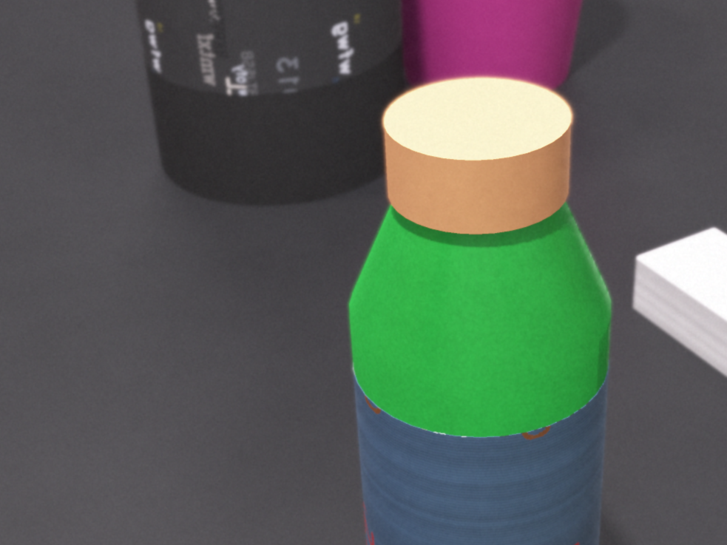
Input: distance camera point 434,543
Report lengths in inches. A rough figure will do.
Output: It's about 9 inches away.
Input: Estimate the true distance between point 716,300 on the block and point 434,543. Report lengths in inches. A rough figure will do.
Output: They're about 5 inches apart.
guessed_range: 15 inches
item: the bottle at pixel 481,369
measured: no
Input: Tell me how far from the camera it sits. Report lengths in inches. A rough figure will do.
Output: About 8 inches from the camera.
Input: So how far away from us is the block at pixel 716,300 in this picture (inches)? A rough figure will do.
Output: Approximately 13 inches.
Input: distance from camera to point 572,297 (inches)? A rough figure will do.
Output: I'd say 8 inches.
